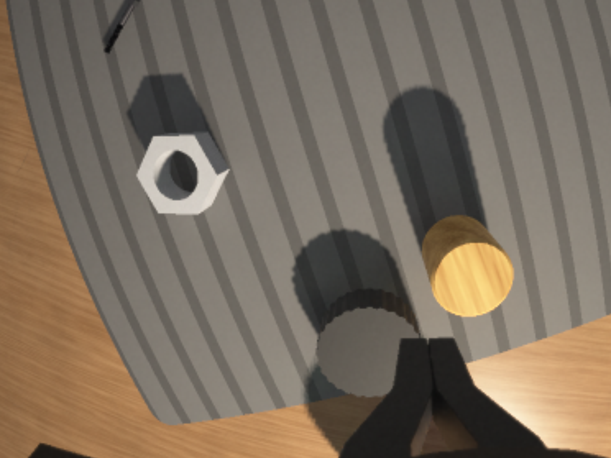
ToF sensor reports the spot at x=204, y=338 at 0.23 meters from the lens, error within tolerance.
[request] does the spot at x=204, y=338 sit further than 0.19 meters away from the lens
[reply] yes
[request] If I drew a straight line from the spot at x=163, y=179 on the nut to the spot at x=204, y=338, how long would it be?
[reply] 0.08 meters
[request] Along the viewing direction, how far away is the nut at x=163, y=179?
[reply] 0.2 meters
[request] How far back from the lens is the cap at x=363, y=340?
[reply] 0.2 meters
